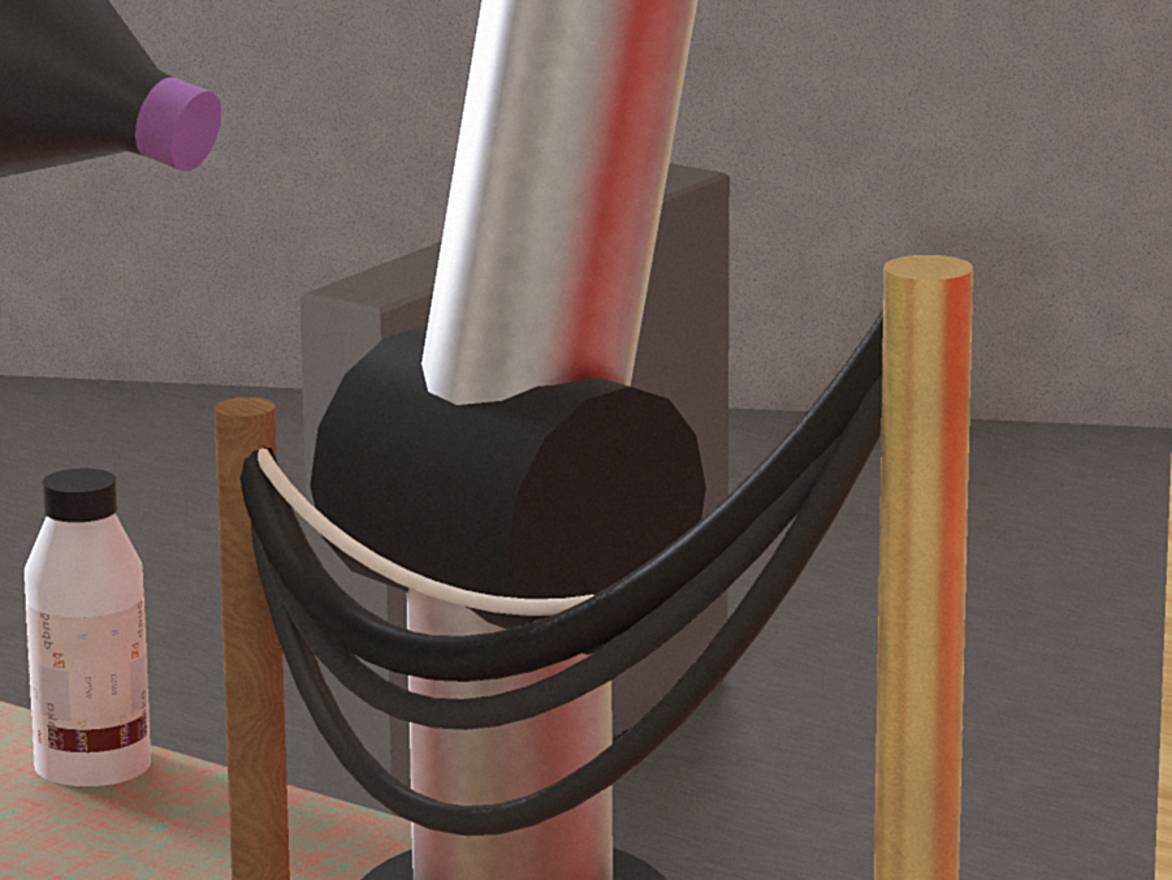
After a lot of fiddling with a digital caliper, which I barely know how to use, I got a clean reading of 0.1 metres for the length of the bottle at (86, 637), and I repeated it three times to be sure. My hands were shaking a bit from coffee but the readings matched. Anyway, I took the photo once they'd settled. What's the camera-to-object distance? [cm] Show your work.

Real size = 10.0 cm (your figure)
Edges: (78, 468), (93, 786)
Apparent size = sqrt((93 - 78)^2 + (786 - 468)^2) = 318 px
Focal length ≈ 4420 px
Distance from the camera = focal length * real size / apparent size = 4420 * 10.0 / 318 = 139.0 cm
